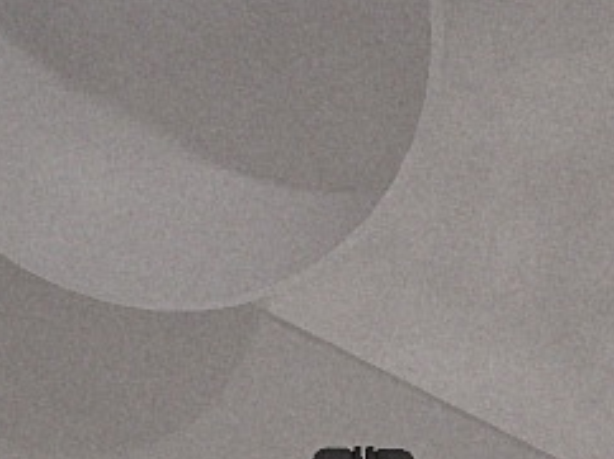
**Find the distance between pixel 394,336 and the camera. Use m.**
0.256m.

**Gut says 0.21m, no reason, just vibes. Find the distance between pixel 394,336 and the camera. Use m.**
0.256m.

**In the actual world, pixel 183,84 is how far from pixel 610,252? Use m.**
0.16m.

